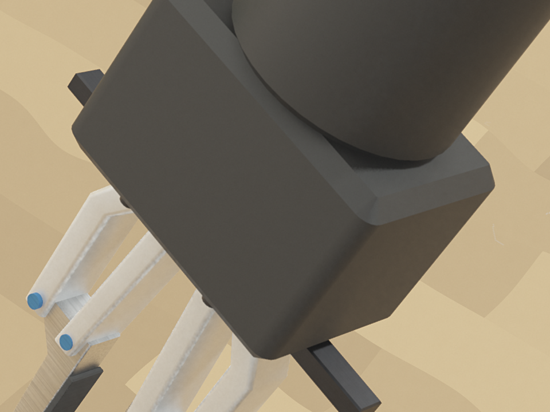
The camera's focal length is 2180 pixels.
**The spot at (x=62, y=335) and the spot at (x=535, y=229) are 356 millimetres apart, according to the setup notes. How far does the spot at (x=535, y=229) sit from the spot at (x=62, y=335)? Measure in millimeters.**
356 millimetres

